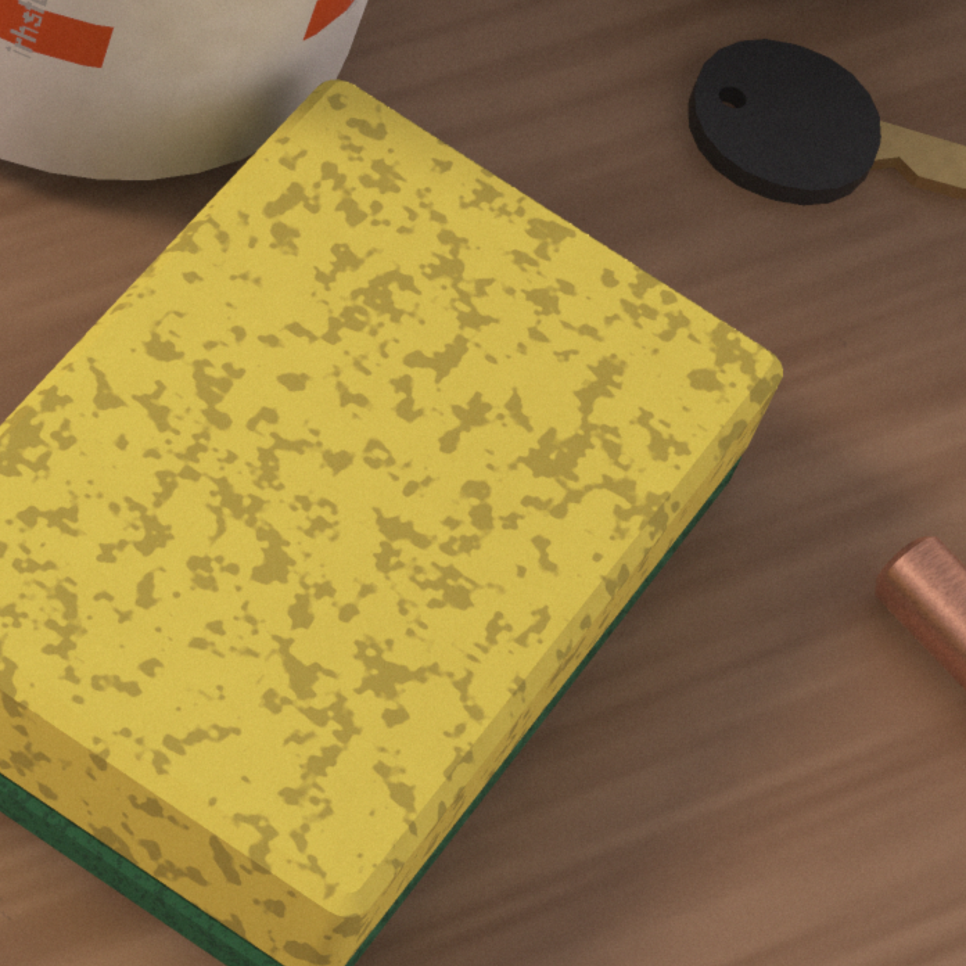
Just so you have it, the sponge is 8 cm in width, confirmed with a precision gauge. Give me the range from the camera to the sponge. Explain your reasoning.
True span ≈ 8.0 cm (as stated)
Opposite edges: (73, 347), (547, 715)
Span in pixels = √((547 - 73)² + (715 - 347)²) = 600 px
Focal length ≈ 4930 px
Depth = focal length × true span / span in pixels = 4930 × 8.0 / 600 = 65.7 cm
